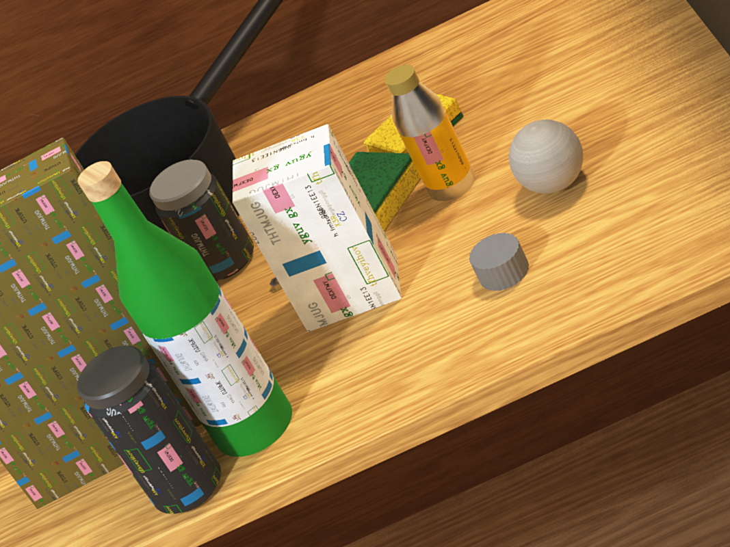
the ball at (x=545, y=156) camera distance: 1.63 metres
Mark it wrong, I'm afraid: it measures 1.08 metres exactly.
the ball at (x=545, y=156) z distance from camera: 1.08 metres
